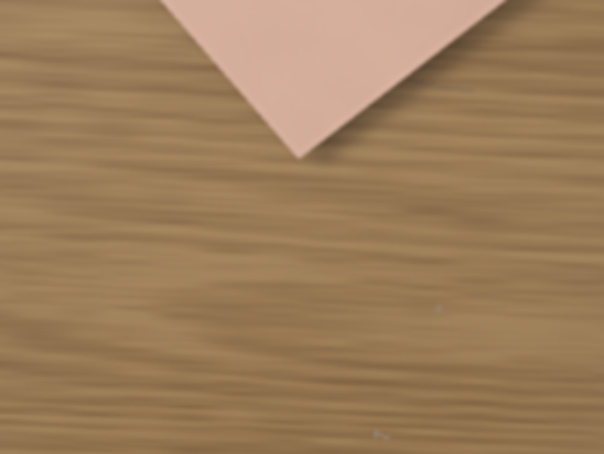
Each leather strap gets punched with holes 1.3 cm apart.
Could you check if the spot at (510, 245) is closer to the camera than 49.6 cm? yes
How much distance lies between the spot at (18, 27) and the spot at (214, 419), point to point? They're about 12.8 cm apart.
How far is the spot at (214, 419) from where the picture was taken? Approximately 41 cm.
